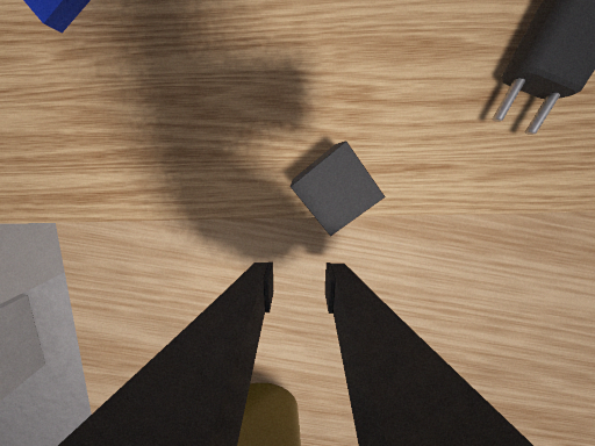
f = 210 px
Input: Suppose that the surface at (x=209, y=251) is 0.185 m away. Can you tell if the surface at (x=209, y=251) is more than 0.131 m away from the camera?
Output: yes
